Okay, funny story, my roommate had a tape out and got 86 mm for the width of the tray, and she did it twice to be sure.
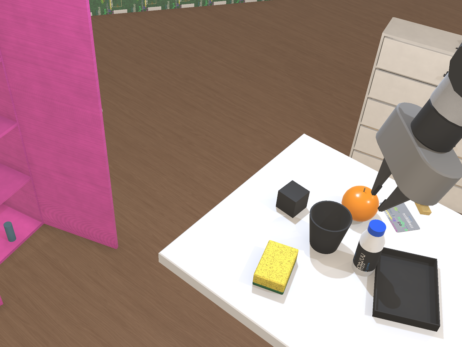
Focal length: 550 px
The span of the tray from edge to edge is 86 mm.
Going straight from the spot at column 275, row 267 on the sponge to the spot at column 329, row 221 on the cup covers 118 mm.
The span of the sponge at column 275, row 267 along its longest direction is 67 mm.
